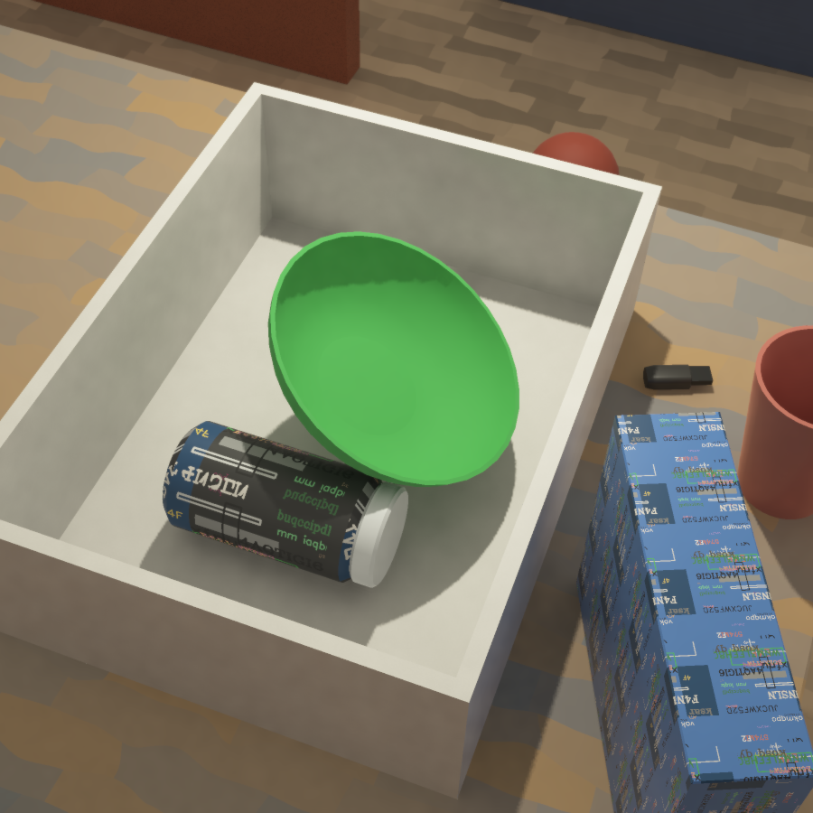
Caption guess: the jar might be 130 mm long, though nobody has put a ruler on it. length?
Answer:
145 mm
